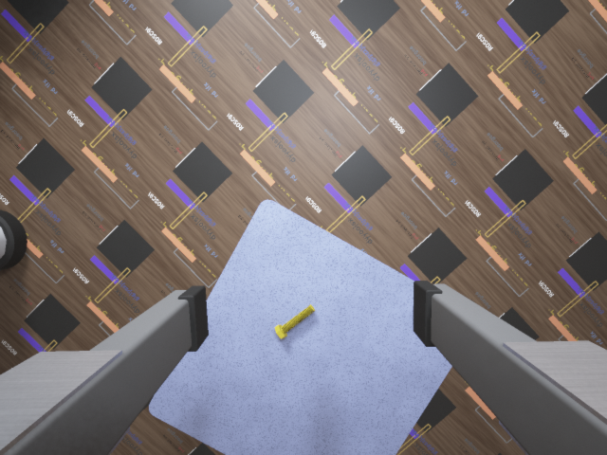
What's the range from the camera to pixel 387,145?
around 38.9 centimetres
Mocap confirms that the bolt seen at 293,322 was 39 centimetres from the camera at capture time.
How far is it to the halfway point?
19.5 centimetres
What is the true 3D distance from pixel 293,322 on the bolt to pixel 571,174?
around 43.9 centimetres
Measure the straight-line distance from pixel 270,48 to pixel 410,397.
around 53.8 centimetres
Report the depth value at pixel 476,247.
around 39.4 centimetres
